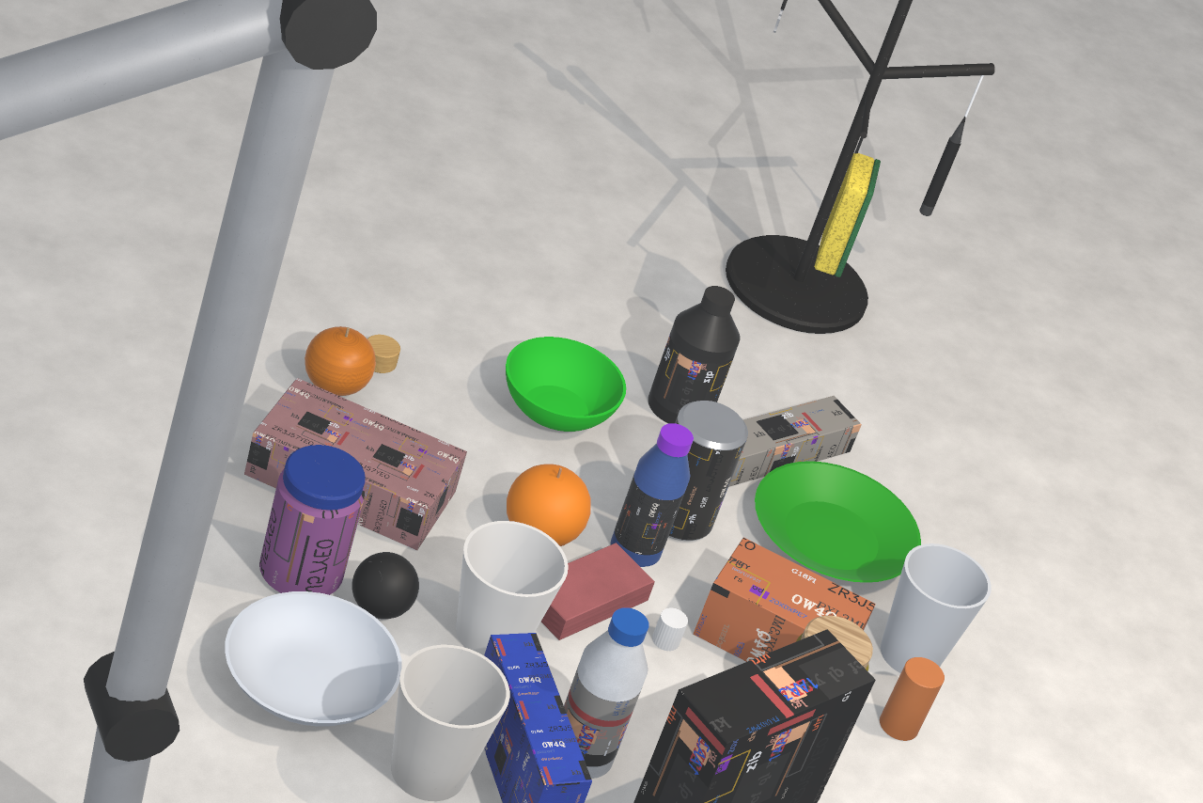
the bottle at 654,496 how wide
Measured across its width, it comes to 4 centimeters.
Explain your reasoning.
Real size ≈ 4.0 cm (given)
Answer: 4.0 cm
